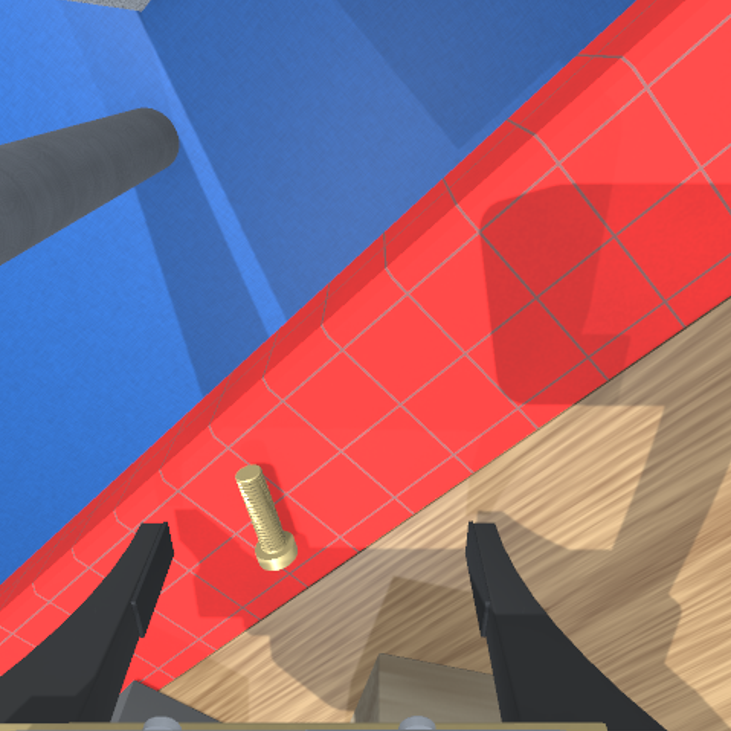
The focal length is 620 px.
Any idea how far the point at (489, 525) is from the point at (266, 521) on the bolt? 1.9 inches
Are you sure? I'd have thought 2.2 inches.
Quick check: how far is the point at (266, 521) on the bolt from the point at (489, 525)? 1.9 inches
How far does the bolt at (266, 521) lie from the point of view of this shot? 5.3 inches
